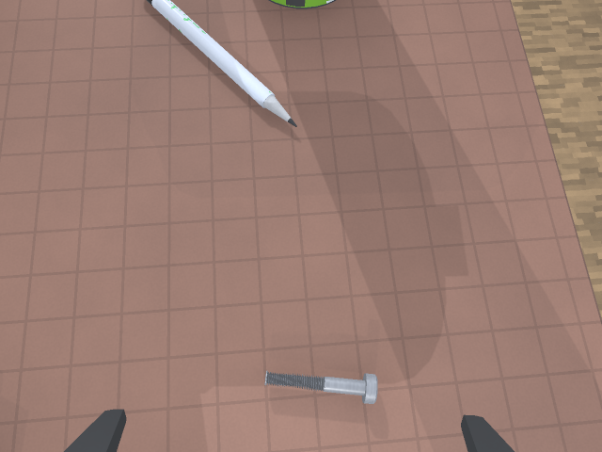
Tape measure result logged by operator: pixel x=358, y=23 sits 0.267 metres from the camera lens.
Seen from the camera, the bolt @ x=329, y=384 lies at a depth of 0.195 metres.
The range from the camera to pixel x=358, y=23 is 0.267 metres.
